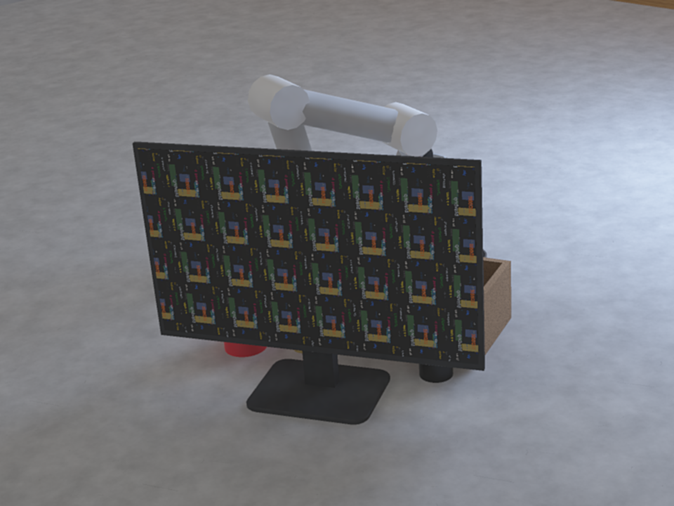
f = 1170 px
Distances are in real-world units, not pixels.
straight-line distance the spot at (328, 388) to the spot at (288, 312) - 0.16m
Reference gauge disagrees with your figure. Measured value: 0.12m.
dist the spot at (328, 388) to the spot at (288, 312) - 0.12m
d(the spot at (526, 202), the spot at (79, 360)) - 0.86m
